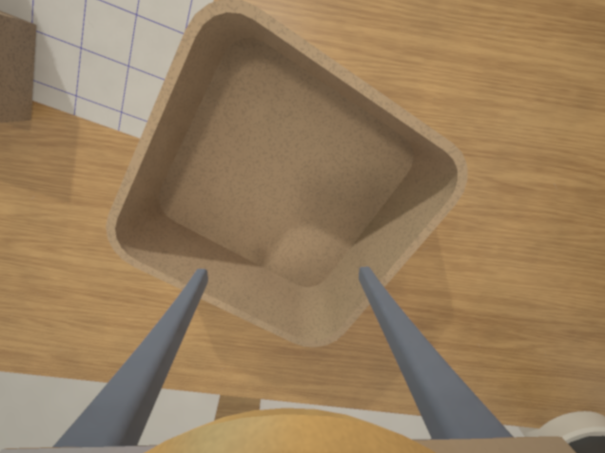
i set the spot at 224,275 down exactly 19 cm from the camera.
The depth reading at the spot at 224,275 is 19 cm.
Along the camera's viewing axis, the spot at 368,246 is 19.9 cm out.
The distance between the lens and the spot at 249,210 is 20.7 cm.
